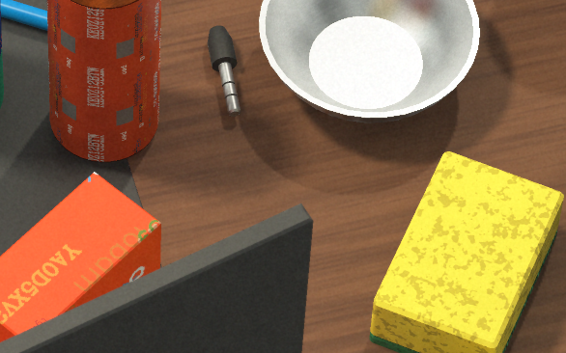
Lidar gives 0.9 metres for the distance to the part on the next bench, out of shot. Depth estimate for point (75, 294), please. 1.48 metres
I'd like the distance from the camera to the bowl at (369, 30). 1.77 metres
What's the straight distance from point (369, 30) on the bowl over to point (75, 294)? 0.35 metres
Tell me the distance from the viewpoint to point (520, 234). 1.67 metres
